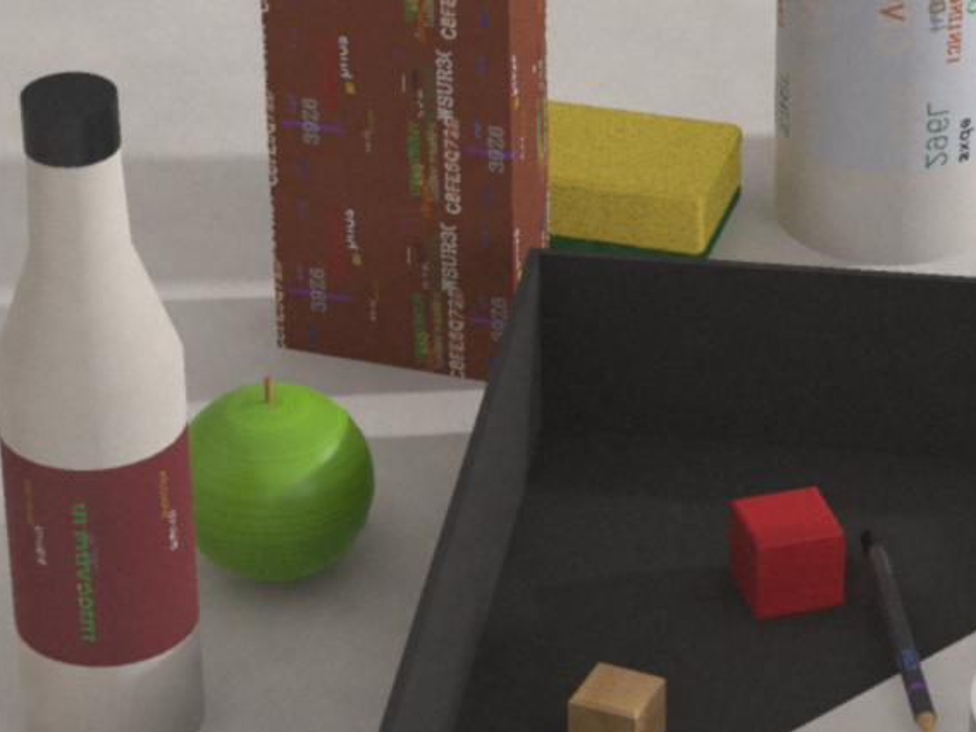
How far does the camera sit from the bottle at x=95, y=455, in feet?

5 ft

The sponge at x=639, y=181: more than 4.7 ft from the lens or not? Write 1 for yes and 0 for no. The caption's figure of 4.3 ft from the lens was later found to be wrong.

1

